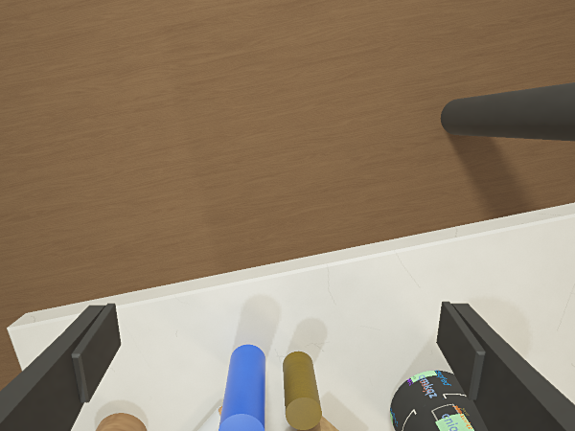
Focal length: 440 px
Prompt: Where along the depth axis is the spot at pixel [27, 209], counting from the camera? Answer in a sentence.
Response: I'd say 44.2 inches.

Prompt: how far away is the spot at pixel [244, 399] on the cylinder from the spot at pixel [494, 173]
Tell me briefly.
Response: Around 42.4 inches, point to point.

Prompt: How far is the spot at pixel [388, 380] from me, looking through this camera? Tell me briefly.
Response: 13.5 inches, roughly.

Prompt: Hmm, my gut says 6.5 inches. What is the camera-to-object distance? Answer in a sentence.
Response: That's 13.5 inches.

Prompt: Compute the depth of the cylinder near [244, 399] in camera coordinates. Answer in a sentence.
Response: That's 10.4 inches.

